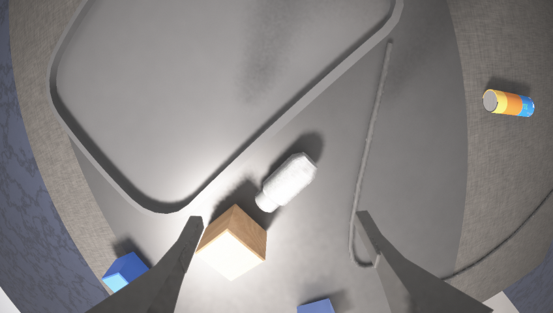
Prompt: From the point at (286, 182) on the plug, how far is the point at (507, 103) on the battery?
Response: around 21.1 centimeters

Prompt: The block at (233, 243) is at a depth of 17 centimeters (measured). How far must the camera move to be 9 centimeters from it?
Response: 8 centimeters

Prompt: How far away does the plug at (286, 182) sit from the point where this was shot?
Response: around 17.1 centimeters

